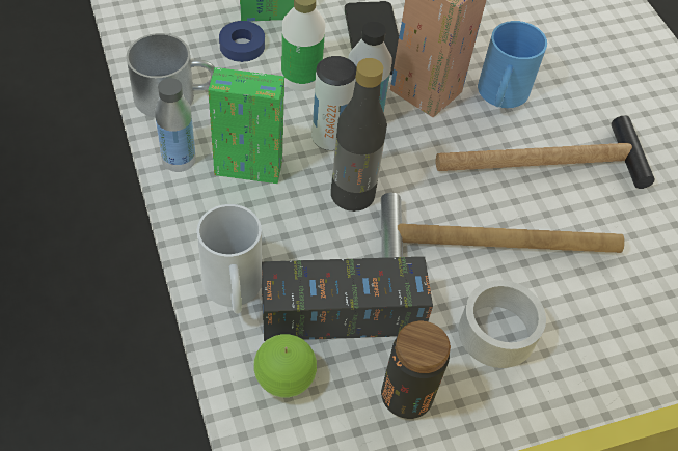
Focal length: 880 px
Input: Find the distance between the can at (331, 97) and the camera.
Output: roughly 1143 mm
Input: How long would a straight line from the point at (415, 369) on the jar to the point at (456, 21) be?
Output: roughly 473 mm
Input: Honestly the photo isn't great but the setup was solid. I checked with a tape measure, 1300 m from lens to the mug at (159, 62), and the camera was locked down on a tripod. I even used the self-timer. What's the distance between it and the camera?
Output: Roughly 1273 mm. The 1300 m figure must have the wrong number or unit.
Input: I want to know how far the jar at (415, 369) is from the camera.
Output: roughly 906 mm
